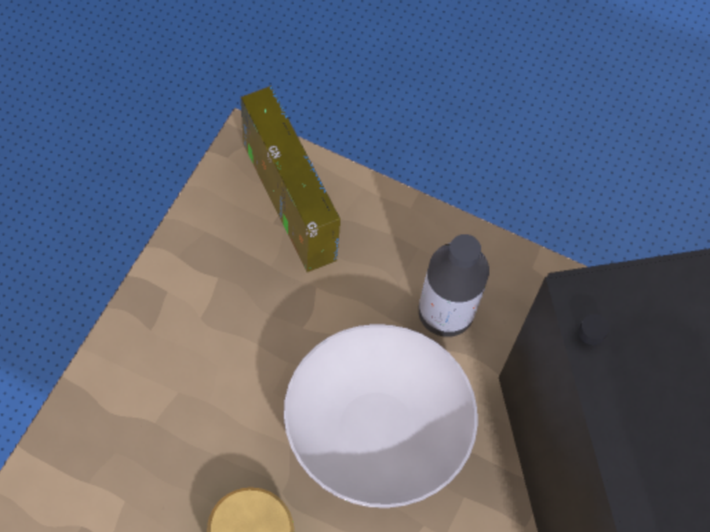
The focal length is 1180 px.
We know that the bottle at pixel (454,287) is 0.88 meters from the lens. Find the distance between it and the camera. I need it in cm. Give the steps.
Distance from the camera = 88.0 cm (from the question)
There's nothing to calculate: the depth is 88.0 cm.
